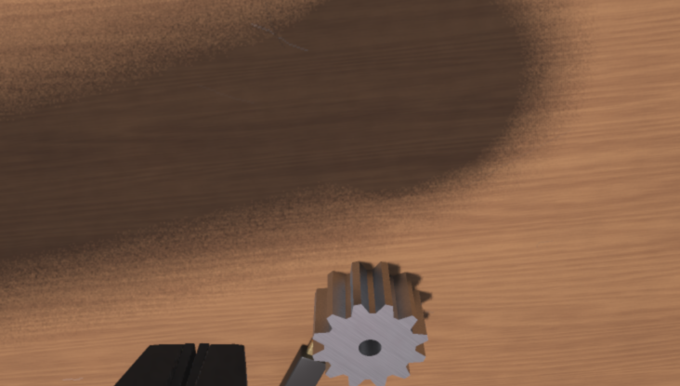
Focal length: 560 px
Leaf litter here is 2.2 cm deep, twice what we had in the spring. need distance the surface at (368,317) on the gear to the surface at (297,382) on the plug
6 cm

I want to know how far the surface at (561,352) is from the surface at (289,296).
11.7 cm

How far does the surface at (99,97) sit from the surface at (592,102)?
15.5 cm

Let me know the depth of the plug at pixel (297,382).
23.3 cm

